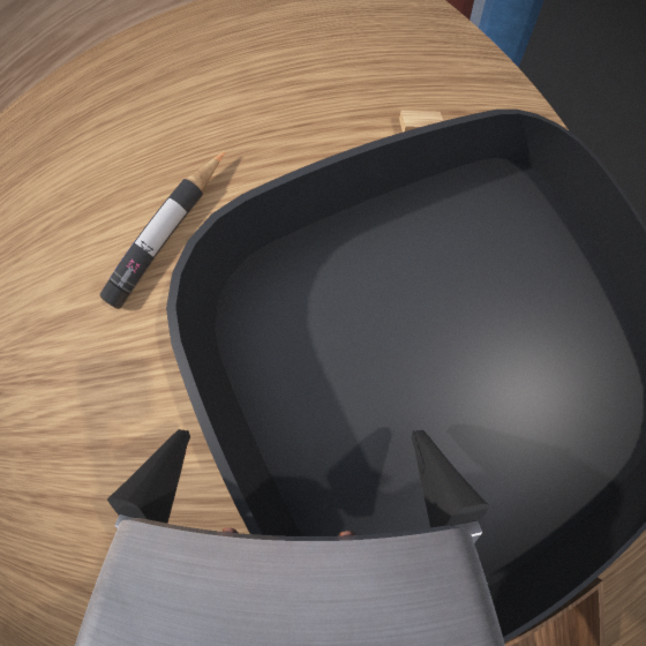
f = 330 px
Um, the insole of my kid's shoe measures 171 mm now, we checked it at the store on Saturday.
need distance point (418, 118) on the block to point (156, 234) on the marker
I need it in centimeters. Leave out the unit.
19.5
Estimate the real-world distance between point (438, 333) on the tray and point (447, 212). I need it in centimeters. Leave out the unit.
7.6
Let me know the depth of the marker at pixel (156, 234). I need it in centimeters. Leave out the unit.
18.2
